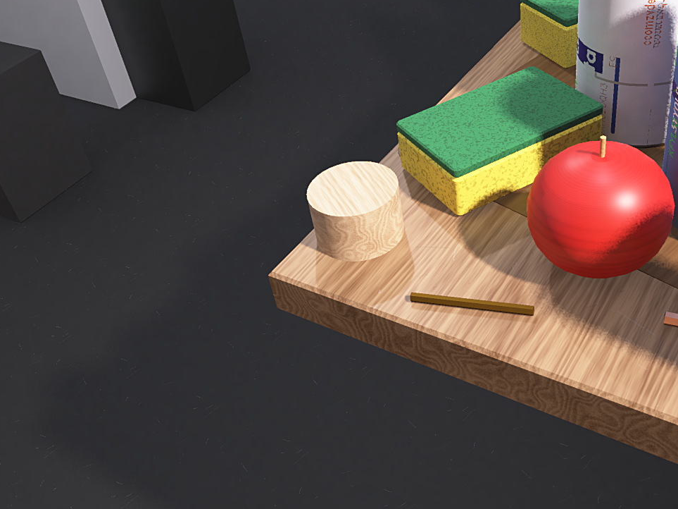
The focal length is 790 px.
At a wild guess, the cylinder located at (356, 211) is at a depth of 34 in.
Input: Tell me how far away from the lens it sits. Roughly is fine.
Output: ~16 in
